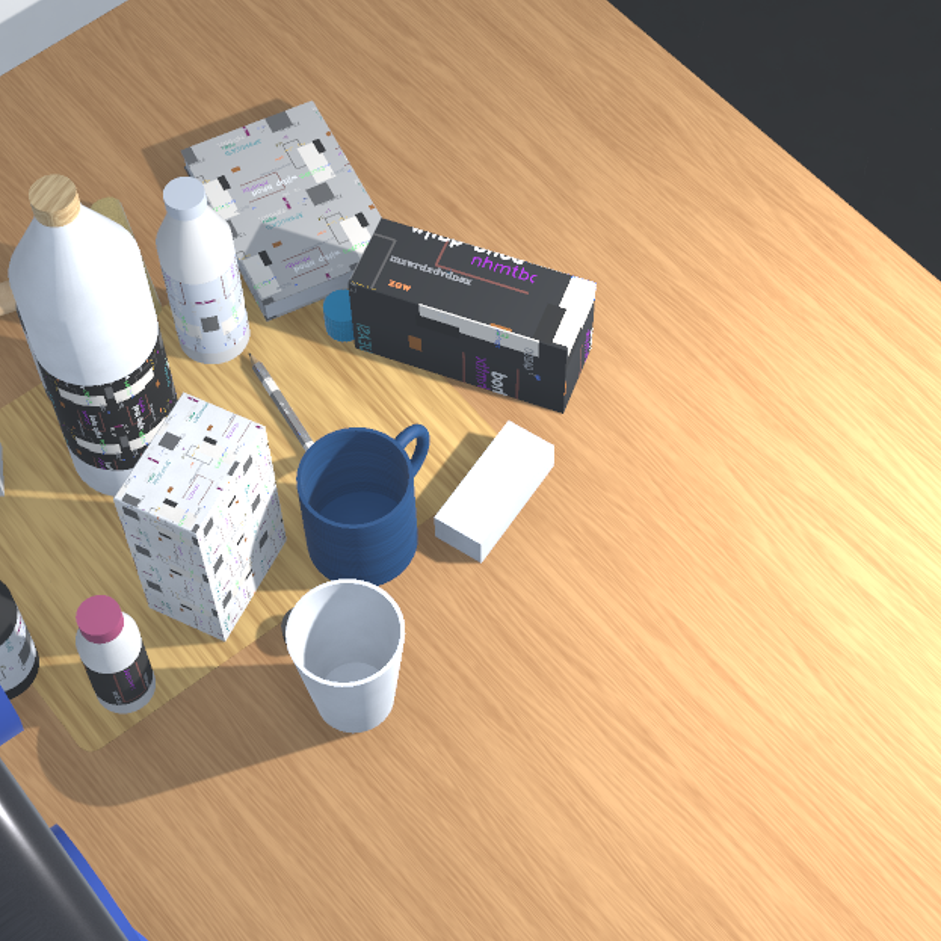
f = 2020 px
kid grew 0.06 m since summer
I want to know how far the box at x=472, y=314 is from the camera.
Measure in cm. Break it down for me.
True span ≈ 18.9 cm
Edges: (351, 276), (589, 351)
Span in the image = √((589 - 351)² + (351 - 276)²) = 250 px
Depth = focal length × true span / span in the image = 2020 × 18.9 / 250 = 152.7 cm
